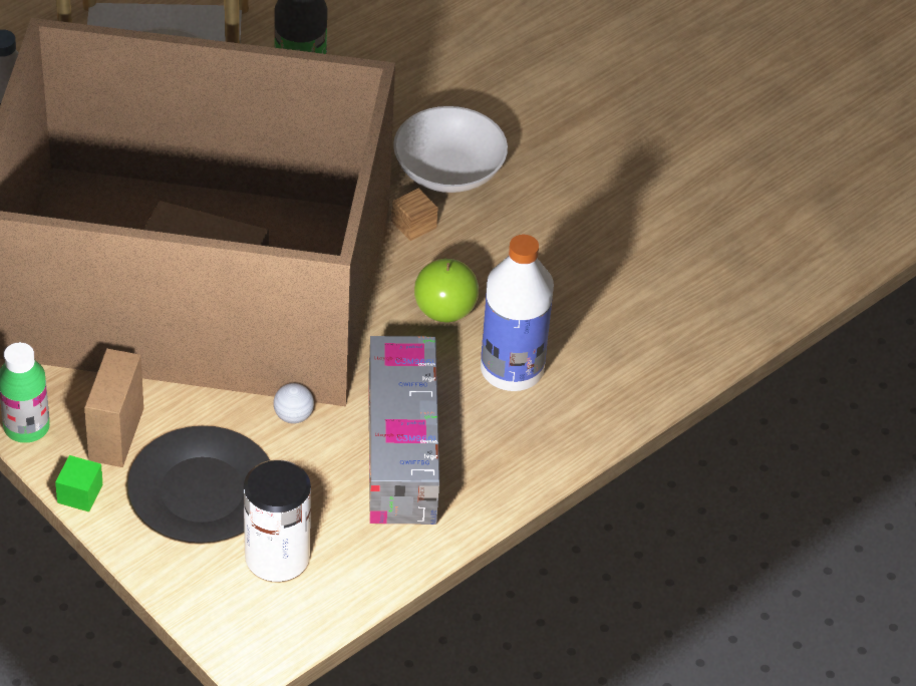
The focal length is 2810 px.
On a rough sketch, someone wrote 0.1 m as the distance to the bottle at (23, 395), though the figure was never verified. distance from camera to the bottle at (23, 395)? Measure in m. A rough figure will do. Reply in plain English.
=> The range from the camera to the bottle at (23, 395) is 2.9 m.
